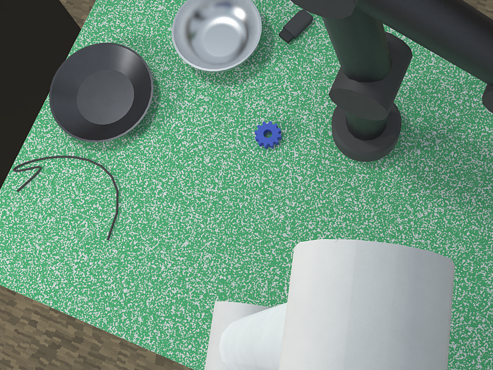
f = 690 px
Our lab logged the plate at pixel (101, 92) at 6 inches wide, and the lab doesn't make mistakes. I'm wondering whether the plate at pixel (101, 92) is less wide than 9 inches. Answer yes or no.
Yes
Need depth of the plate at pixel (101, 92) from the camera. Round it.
39 inches.
